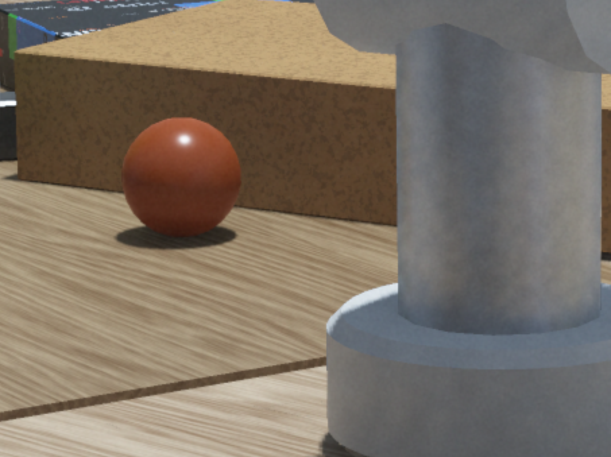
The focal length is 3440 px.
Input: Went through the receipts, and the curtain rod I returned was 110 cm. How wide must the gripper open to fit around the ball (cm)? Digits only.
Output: 3.9
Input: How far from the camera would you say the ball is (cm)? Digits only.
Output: 112.3
